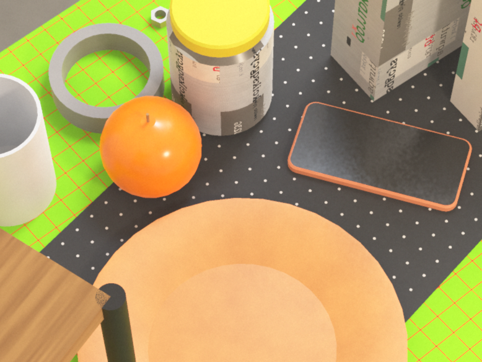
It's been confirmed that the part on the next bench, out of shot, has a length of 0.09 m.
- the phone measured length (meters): 0.14
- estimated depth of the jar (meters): 1.21
